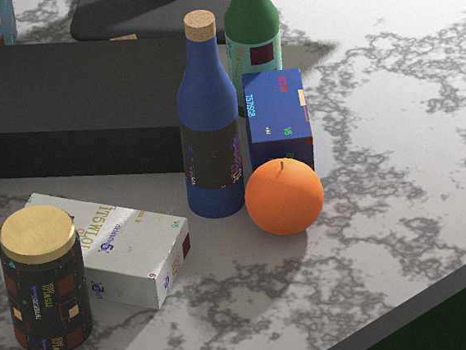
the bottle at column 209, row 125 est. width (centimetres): 6
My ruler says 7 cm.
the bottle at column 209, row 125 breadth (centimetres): 7
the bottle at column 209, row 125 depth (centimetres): 224
